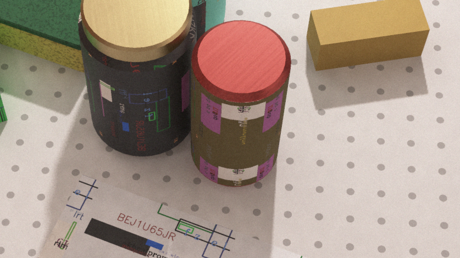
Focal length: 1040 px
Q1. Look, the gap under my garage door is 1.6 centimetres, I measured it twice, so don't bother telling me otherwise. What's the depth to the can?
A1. 67 centimetres

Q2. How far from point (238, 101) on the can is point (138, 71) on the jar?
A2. 7 centimetres

